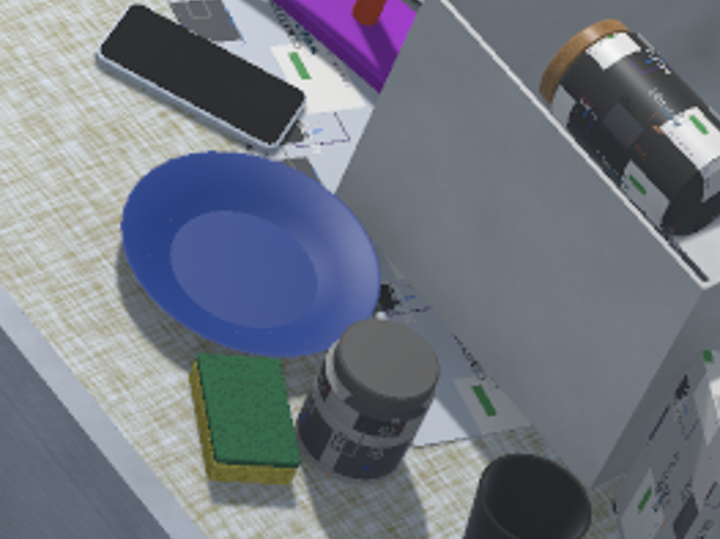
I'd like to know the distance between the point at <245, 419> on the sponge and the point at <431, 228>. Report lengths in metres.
Straight-line distance, the point at <245, 419> on the sponge to the point at <431, 228>: 0.23 metres.
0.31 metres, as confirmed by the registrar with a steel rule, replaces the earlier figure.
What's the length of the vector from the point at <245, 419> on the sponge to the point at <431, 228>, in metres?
Between the point at <245, 419> on the sponge and the point at <431, 228>, the distance is 0.31 metres.
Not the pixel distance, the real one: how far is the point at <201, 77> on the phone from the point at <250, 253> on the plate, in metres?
As the crow flies, the point at <201, 77> on the phone to the point at <250, 253> on the plate is 0.23 metres.
